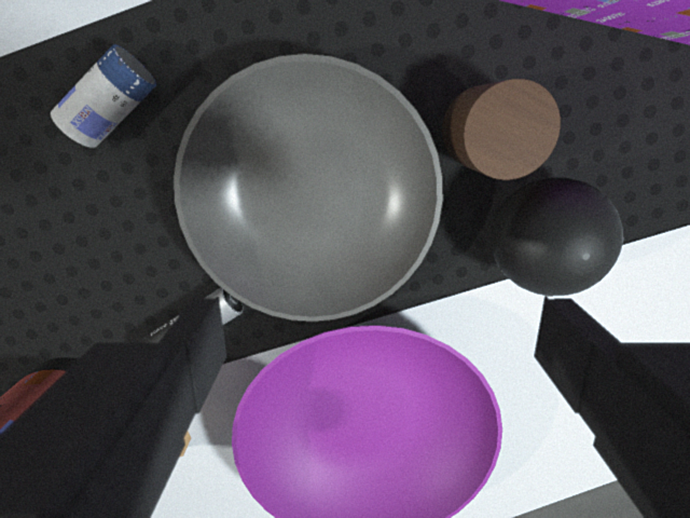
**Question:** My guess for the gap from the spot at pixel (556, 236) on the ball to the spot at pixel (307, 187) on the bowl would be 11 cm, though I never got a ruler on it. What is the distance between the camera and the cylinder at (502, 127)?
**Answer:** 20.8 cm

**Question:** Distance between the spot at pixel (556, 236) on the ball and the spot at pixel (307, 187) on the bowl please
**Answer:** 13.9 cm

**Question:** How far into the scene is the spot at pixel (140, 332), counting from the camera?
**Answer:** 28.9 cm

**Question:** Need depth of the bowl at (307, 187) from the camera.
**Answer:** 25.5 cm

